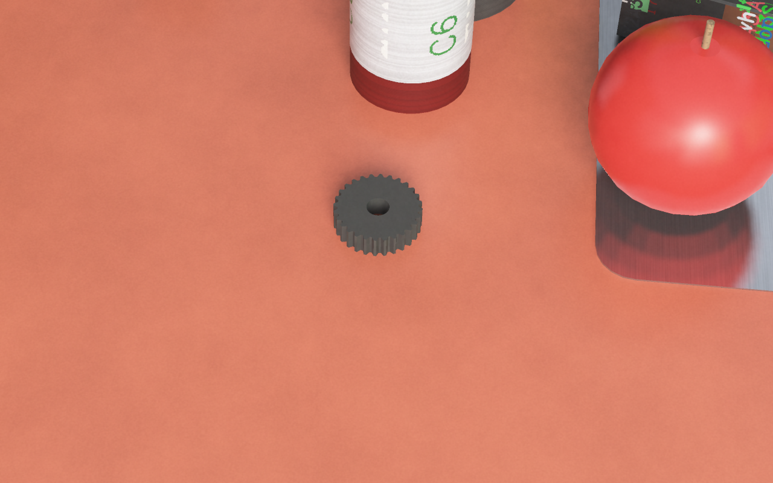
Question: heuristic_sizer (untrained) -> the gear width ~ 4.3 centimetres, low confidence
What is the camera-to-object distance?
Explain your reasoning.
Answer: Real size ≈ 2.9 cm
Edges: (333, 214), (421, 214)
Size in the image = 421 - 333 = 88 px
Focal length ≈ 1590 px
Distance = focal length · real size / size in the image = 1590 · 2.9 / 88 = 52.4 cm
